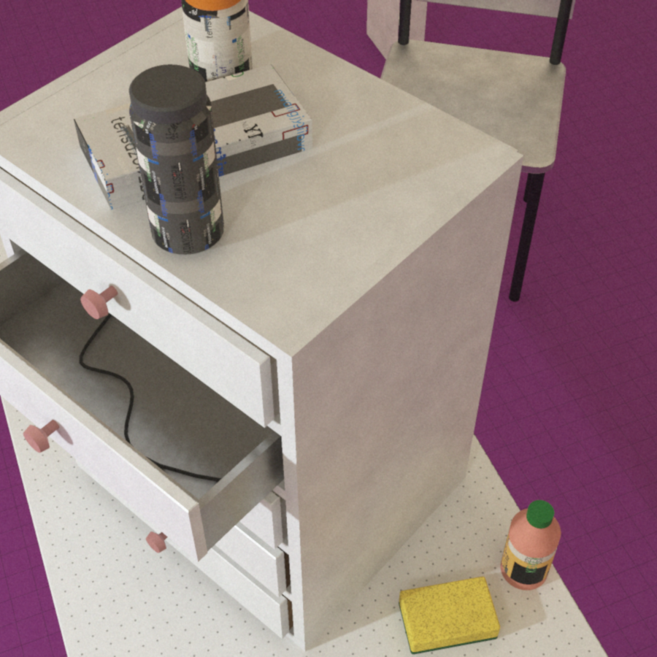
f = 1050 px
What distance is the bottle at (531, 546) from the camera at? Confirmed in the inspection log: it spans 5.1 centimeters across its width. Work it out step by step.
Actual size ≈ 5.1 cm (your figure)
Edges: (506, 538), (555, 551)
Size in the image = √((555 - 506)² + (551 - 538)²) = 51 px
Distance = focal length × actual size / size in the image = 1050 × 5.1 / 51 = 105.0 cm
